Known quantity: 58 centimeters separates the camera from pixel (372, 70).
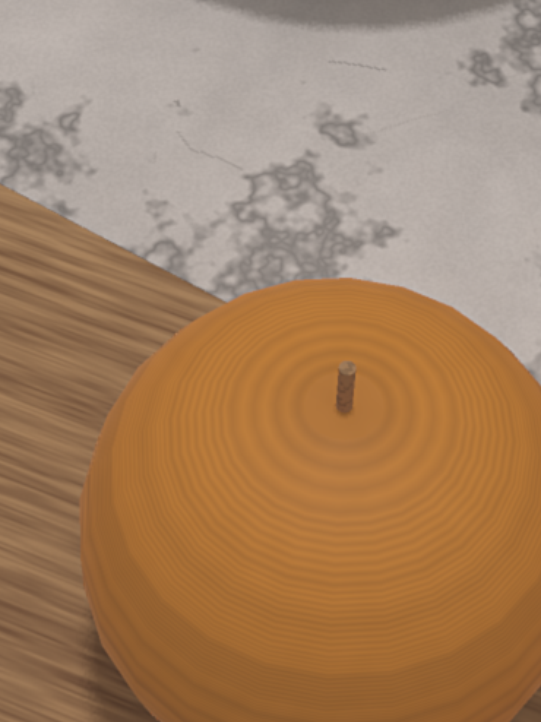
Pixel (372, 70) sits 58 centimeters from the camera.
